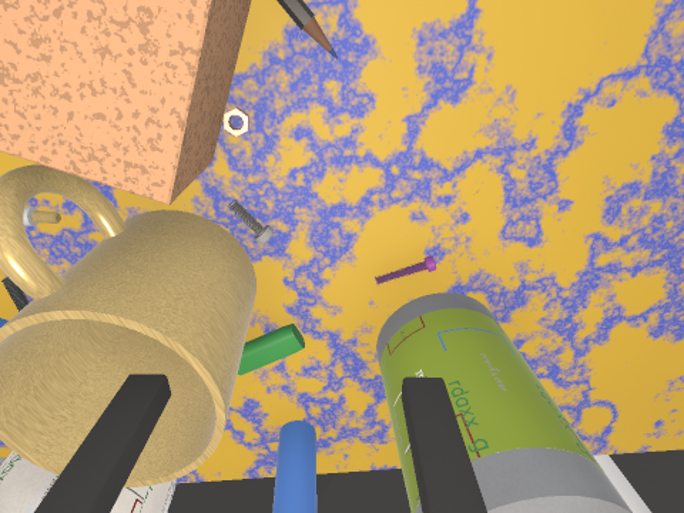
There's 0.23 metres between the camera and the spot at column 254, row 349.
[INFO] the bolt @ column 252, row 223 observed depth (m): 0.2
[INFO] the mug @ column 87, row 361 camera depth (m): 0.19
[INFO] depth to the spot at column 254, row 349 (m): 0.23
